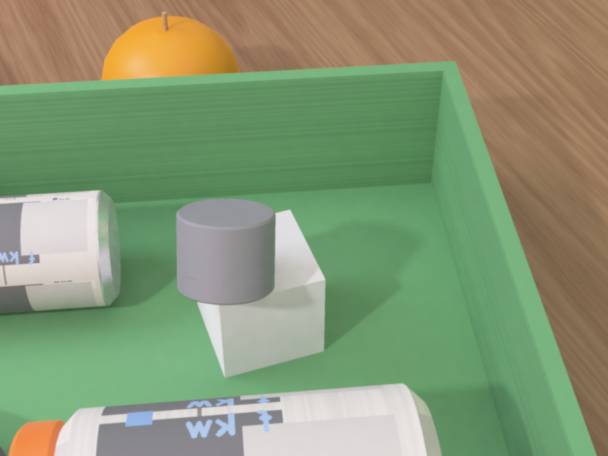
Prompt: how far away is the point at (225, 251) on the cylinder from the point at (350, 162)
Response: around 6.2 inches

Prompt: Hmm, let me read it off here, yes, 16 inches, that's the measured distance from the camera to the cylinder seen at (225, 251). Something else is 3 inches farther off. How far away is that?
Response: 19 inches

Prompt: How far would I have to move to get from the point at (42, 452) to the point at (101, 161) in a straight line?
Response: around 8.7 inches

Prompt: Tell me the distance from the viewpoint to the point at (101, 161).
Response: around 21 inches

